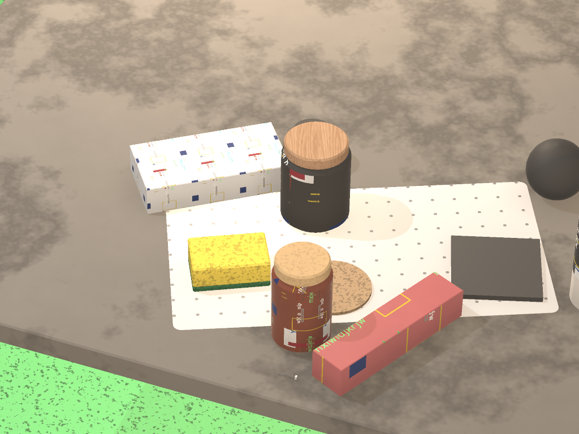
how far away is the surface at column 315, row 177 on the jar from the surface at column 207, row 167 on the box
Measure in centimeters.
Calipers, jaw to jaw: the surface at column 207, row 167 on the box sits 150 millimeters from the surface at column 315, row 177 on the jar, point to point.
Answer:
15 cm
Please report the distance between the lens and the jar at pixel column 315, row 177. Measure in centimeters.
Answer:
roughly 242 cm
